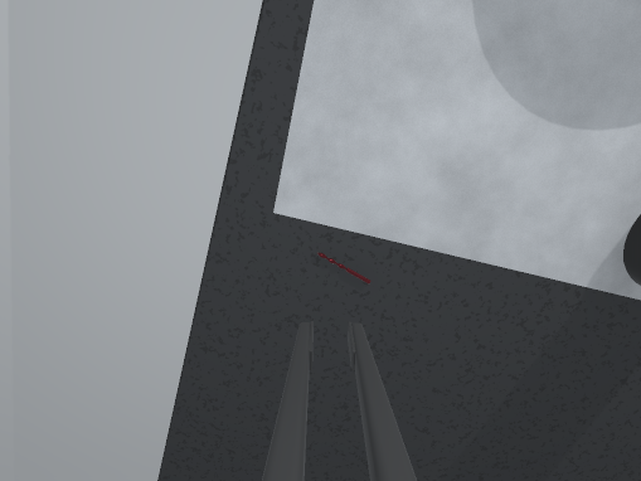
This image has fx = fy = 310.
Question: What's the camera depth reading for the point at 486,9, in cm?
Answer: It's about 19.5cm away.

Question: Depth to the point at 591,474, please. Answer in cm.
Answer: The depth is 32.4cm.

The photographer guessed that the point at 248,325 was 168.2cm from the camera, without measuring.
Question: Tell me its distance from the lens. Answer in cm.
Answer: It's roughly 27.8cm from the lens.

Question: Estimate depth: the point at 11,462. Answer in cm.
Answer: Somewhere near 129.5cm.

